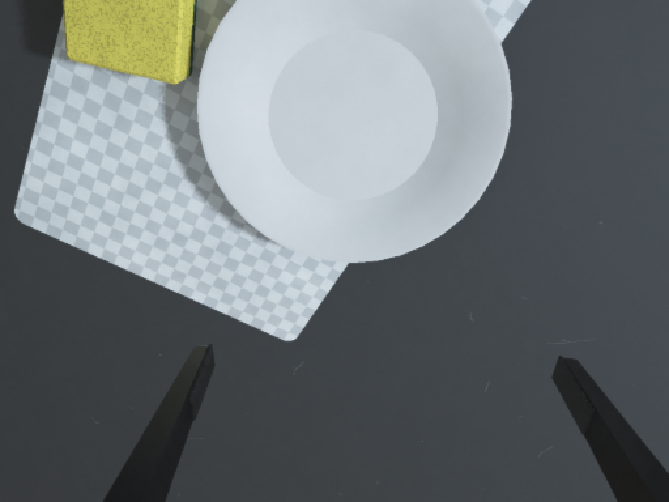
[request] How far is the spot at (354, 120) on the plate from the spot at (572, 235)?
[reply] Roughly 7.8 inches
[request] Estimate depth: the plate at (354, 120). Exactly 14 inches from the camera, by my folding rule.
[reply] 14 inches
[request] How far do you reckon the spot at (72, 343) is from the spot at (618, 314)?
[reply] Roughly 21.2 inches
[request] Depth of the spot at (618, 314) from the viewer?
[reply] Roughly 17.5 inches
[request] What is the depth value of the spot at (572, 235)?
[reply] Roughly 15.9 inches
